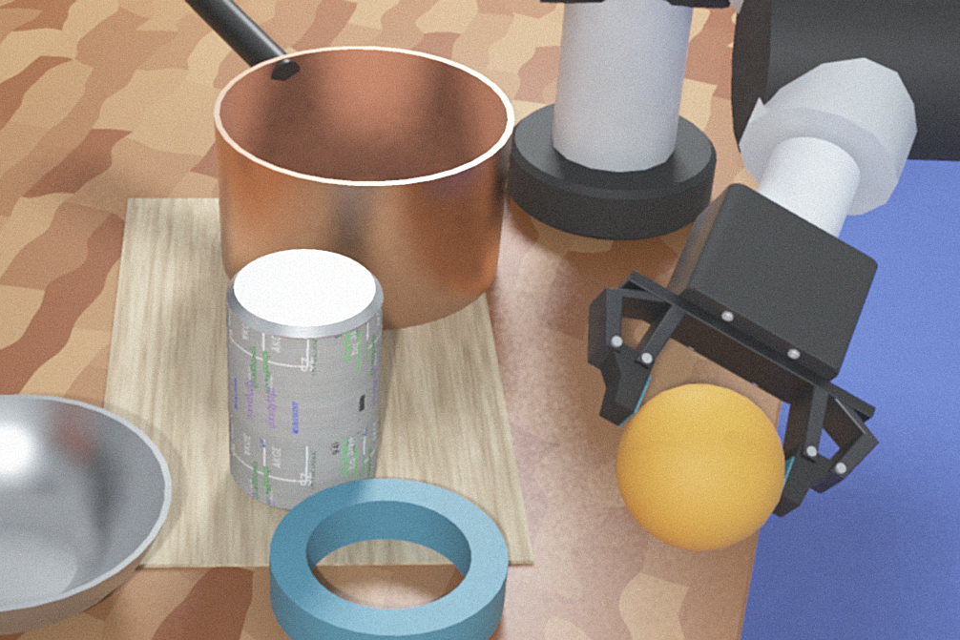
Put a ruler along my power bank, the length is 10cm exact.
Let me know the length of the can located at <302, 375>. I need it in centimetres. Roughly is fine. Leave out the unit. 12
